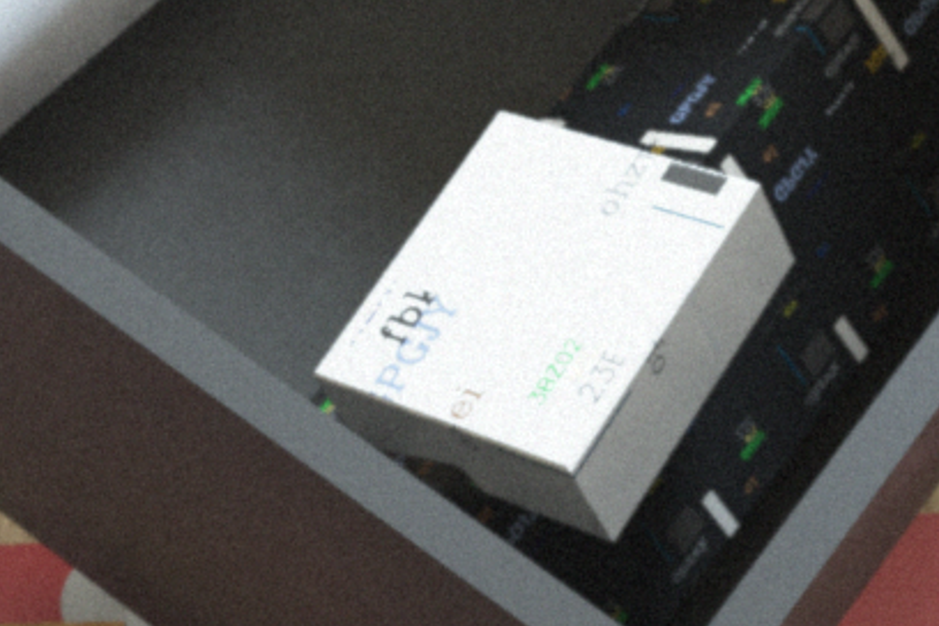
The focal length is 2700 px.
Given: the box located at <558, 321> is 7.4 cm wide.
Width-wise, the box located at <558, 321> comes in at 7.4 cm.
